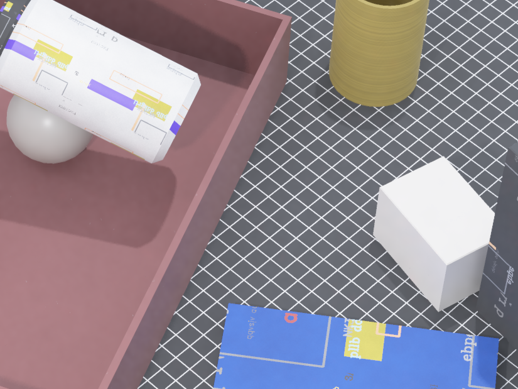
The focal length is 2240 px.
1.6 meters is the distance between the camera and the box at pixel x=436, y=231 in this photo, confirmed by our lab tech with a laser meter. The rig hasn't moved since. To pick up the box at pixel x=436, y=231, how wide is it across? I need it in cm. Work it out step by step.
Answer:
Distance from the camera = 160.0 cm (given)
Endpoints: (396, 179), (481, 280)
Size in pixels = sqrt((481 - 396)^2 + (280 - 179)^2) = 132 px
True size = distance from the camera * size in pixels / focal length = 160.0 * 132 / 2240 = 9.4 cm
